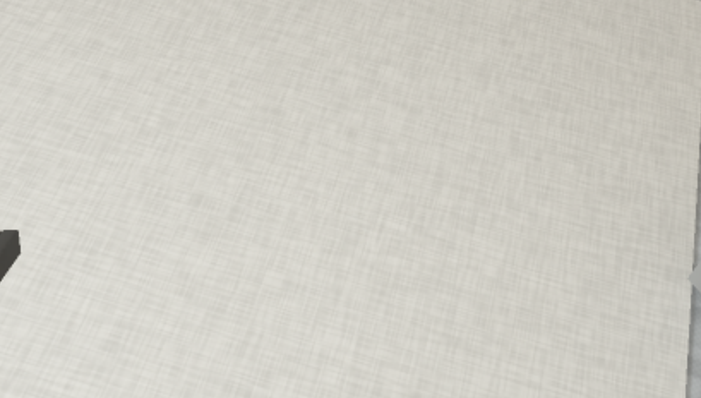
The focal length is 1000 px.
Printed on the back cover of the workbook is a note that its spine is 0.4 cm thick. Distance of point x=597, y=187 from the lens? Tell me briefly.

39.7 cm, roughly.

